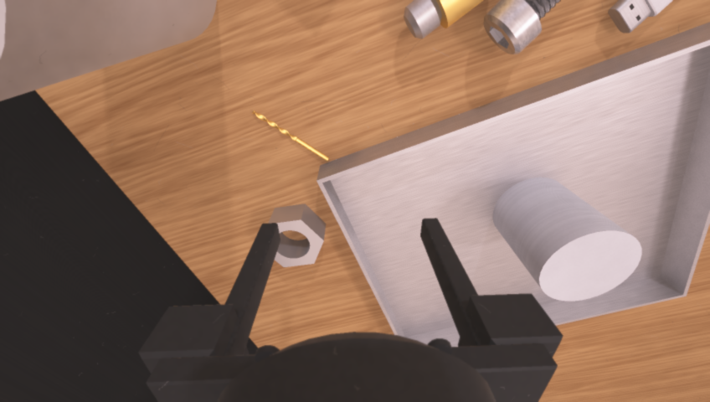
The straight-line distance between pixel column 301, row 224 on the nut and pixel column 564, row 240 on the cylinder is 5.8 in.
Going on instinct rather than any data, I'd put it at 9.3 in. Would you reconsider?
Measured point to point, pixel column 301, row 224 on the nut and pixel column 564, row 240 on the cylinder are 5.8 in apart.
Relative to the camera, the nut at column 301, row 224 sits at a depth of 7.3 in.
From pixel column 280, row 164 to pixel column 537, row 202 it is 6.3 in.
